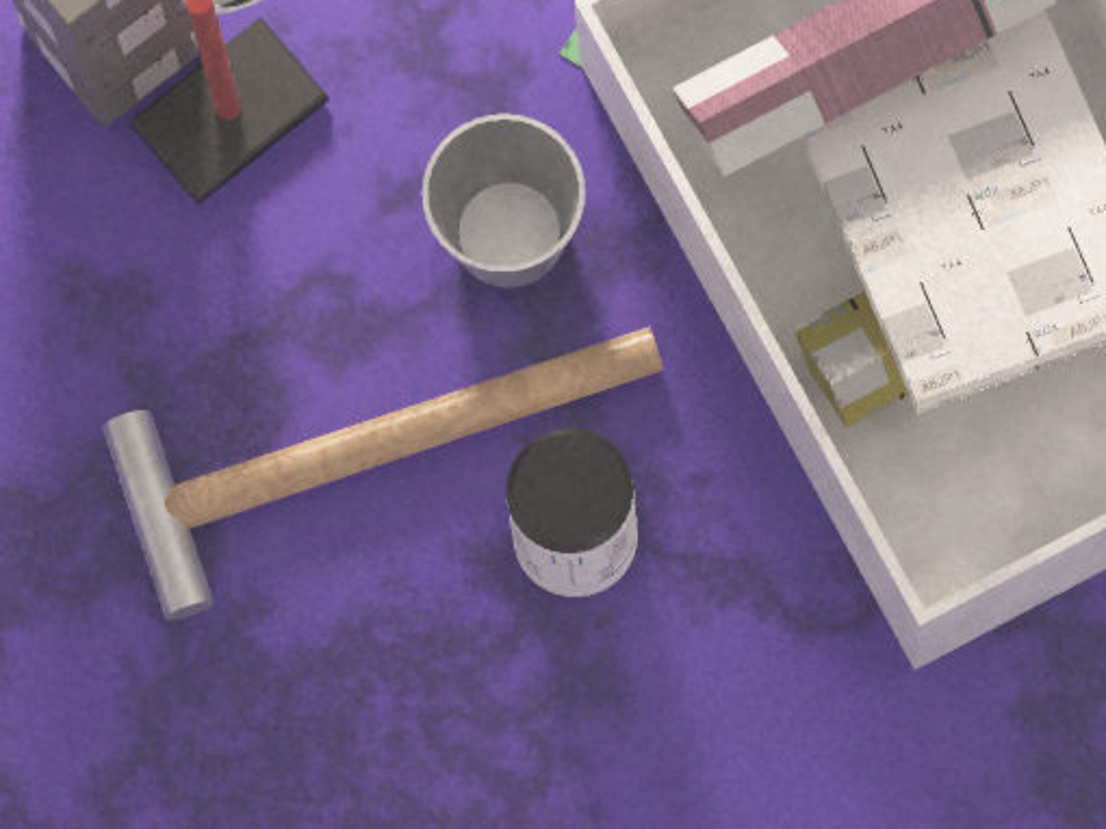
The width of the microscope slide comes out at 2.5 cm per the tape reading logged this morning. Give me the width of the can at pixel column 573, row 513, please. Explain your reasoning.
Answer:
Depth ≈ 363.5 cm
Endpoints: (511, 519), (634, 506)
Size in pixels = sqrt((634 - 511)^2 + (519 - 506)^2) = 124 px
Focal length ≈ 7030 px
True size = depth * size in pixels / focal length = 363.5 * 124 / 7030 = 6.4 cm
